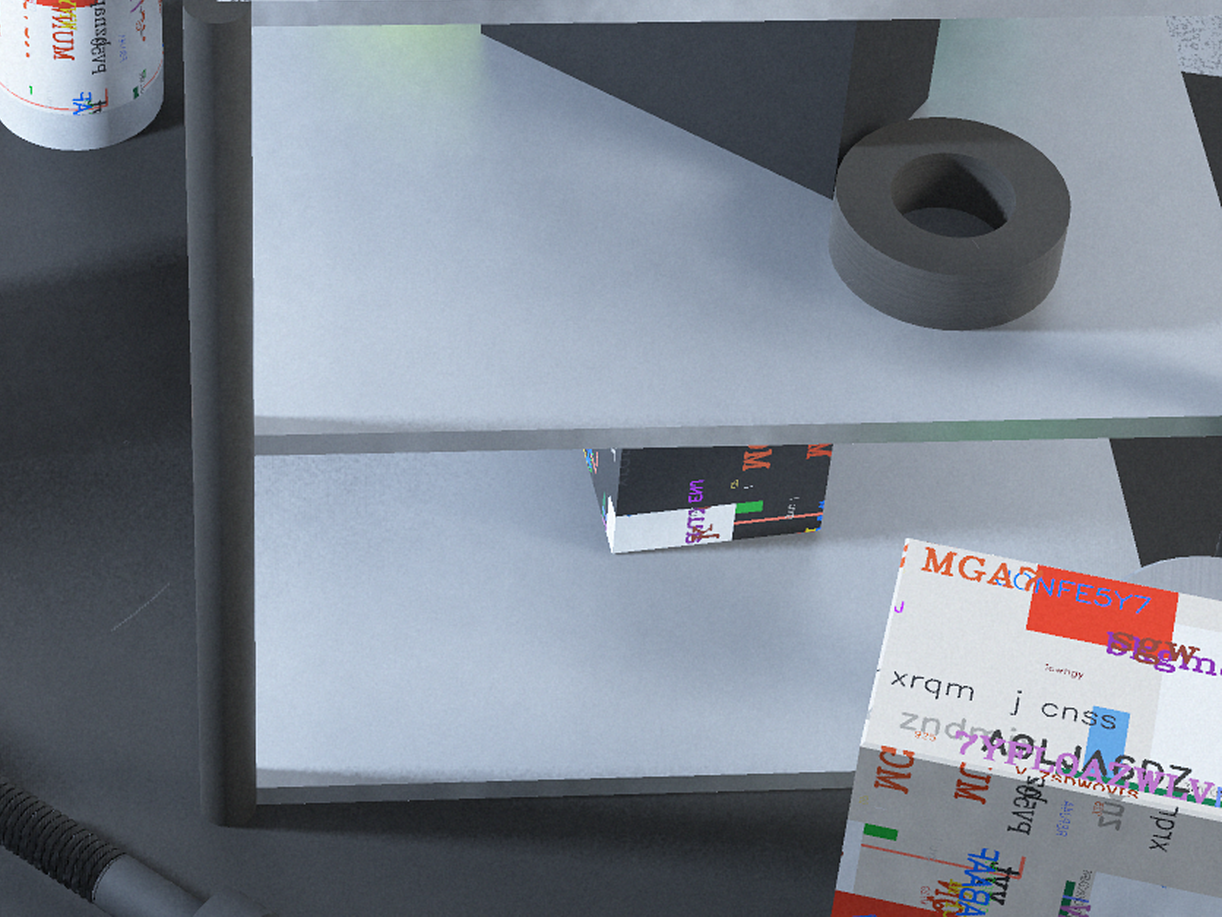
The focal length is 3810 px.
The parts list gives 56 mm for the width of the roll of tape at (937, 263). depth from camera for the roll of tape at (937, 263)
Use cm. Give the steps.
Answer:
True size = 5.6 cm (as stated)
Edge pixels: (832, 205), (1064, 241)
Apparent size = √((1064 - 832)² + (241 - 205)²) = 235 px
Depth = focal length · true size / apparent size = 3810 · 5.6 / 235 = 90.8 cm
